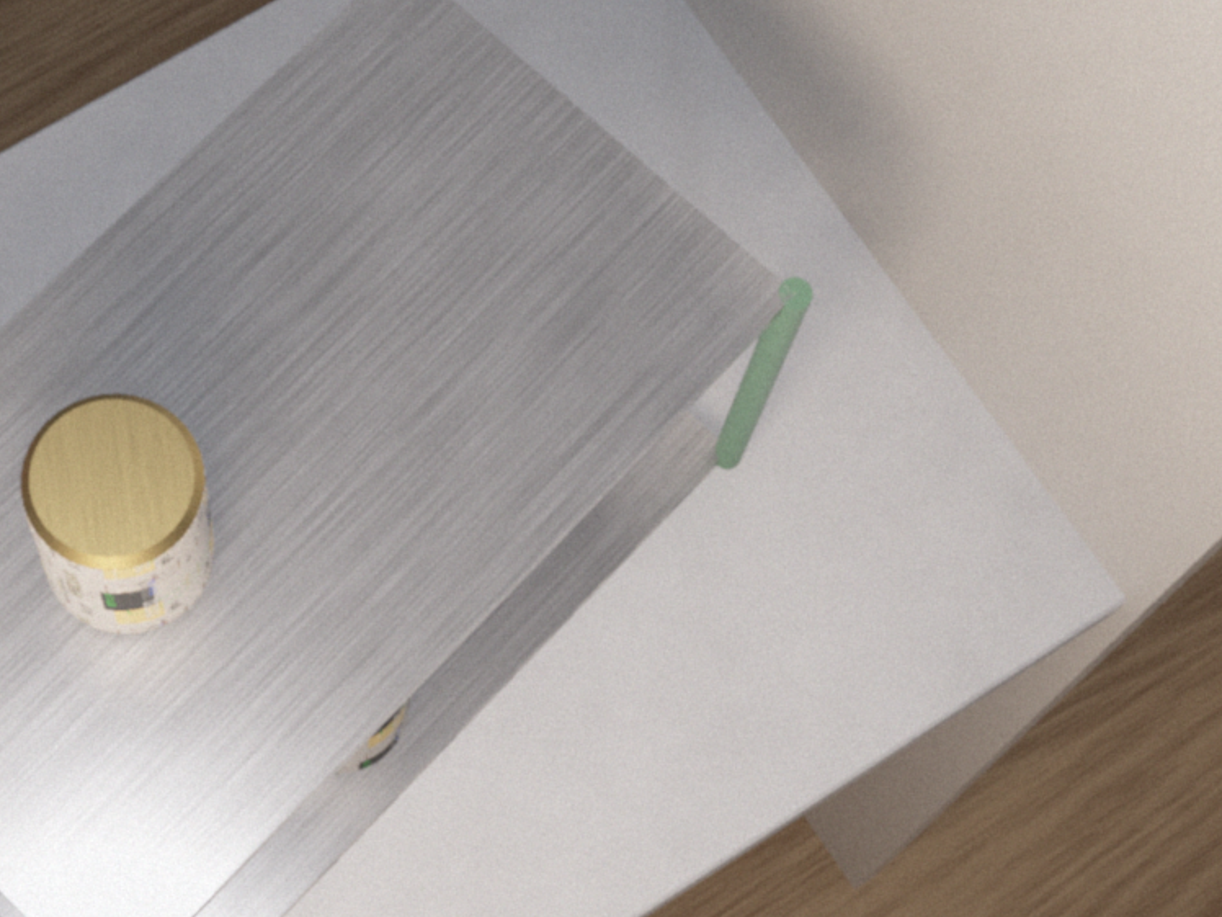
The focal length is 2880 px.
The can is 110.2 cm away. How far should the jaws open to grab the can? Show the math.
Depth: about 110.2 cm (from the question)
Opposite edges: (31, 531), (206, 496)
Size in pixels = sqrt((206 - 31)^2 + (531 - 496)^2) = 178 px
True size = depth * size in pixels / focal length = 110.2 * 178 / 2880 = 6.8 cm
